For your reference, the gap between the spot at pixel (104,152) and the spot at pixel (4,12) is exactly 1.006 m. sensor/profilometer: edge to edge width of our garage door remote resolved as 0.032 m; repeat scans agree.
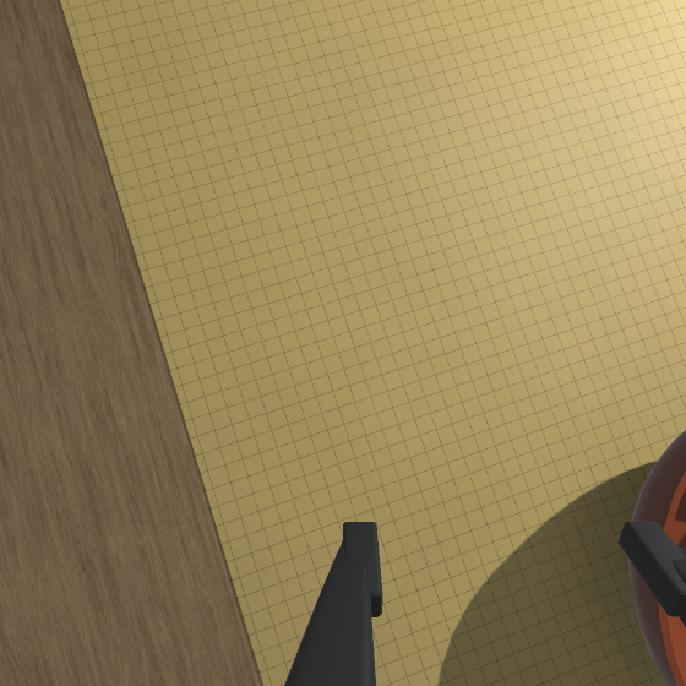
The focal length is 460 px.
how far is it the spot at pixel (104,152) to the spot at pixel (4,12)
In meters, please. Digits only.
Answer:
1.006
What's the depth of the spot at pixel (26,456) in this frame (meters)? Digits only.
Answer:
0.804
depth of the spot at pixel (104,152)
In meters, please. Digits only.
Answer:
0.236
